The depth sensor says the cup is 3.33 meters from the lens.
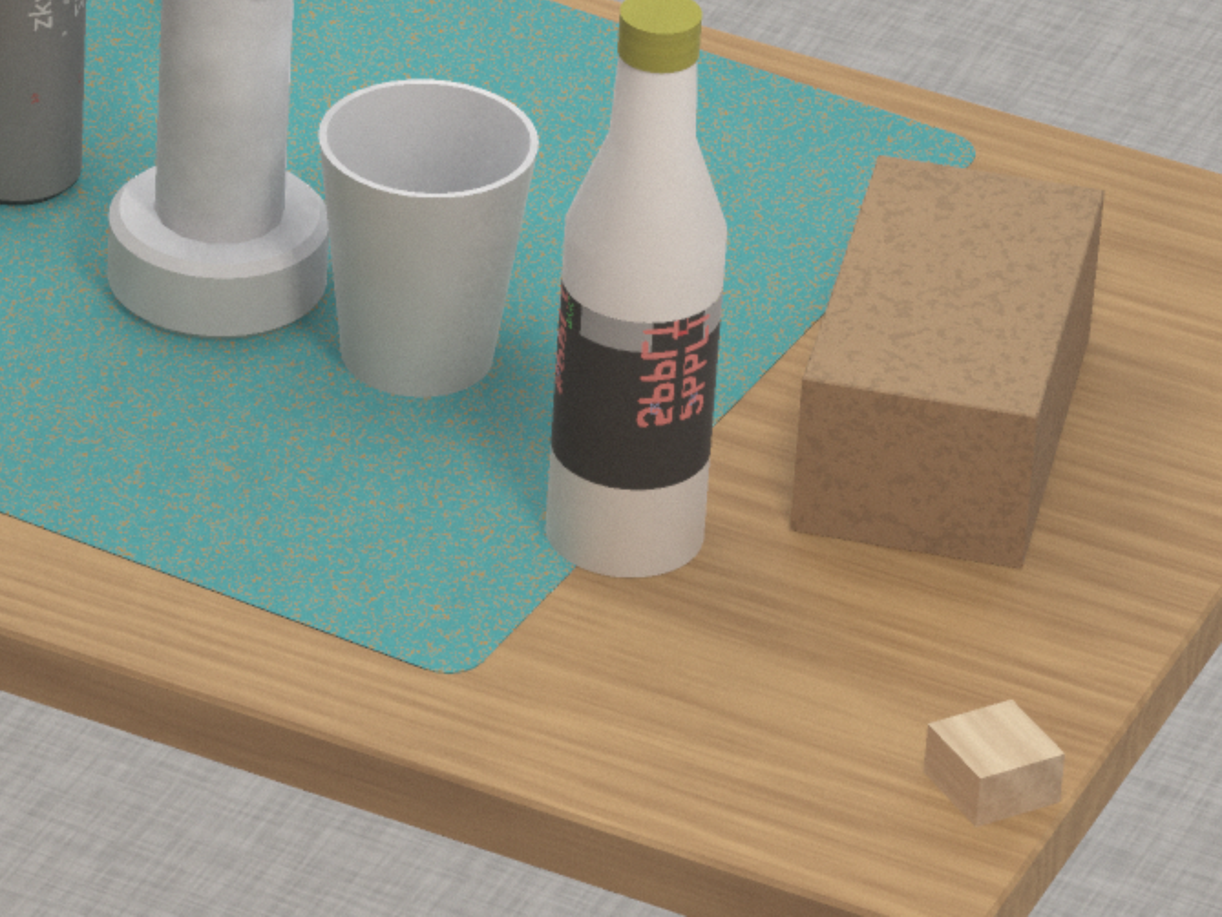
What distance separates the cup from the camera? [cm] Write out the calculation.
Distance from the camera ≈ 333.0 cm (as stated)
Answer: 333.0 cm
